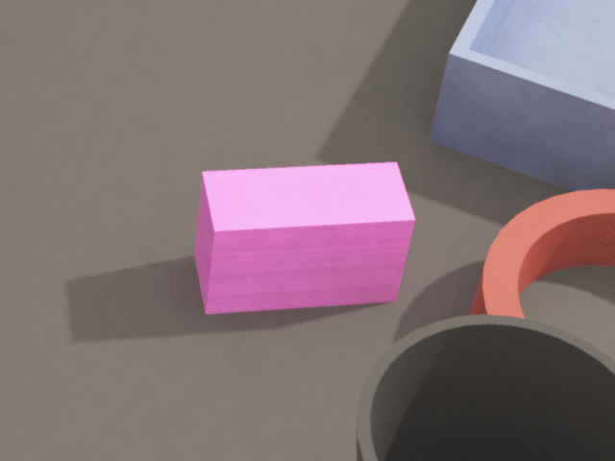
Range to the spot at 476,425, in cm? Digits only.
40.3

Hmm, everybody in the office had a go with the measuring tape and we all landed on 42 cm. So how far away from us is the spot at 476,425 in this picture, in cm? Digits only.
42

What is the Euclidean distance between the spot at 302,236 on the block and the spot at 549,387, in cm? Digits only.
10.5

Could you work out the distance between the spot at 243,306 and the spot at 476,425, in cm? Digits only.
10.7

